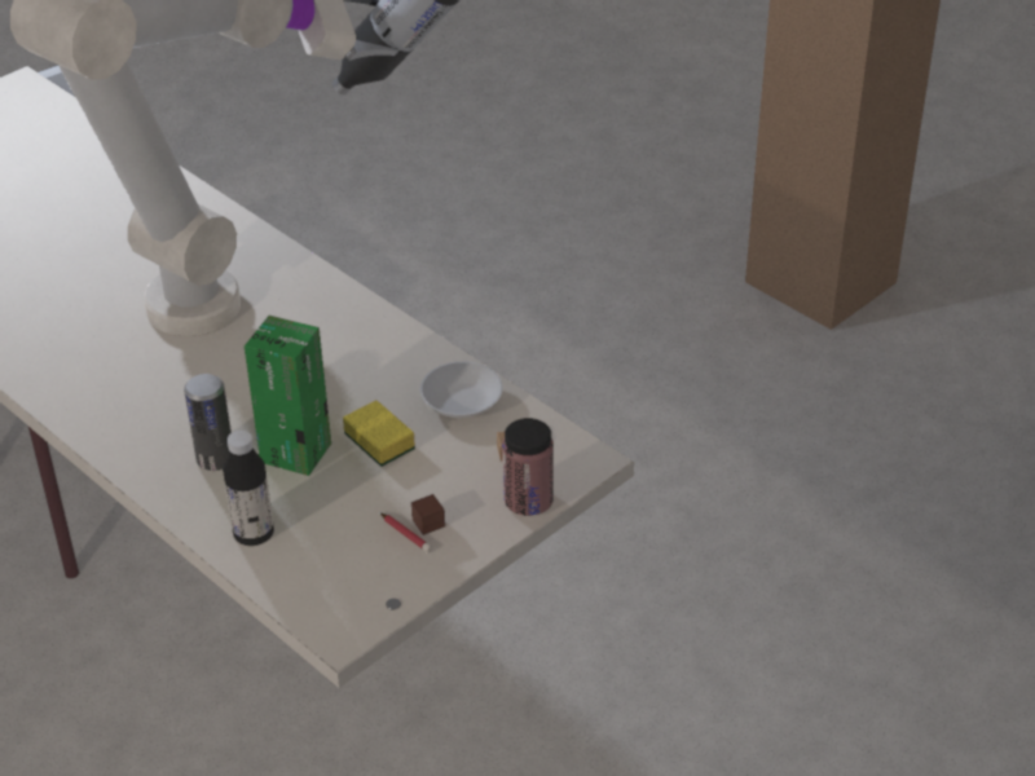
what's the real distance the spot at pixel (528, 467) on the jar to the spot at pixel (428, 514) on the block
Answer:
Roughly 0.14 m.
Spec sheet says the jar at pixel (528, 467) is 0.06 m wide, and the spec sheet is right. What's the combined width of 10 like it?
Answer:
0.6 m.
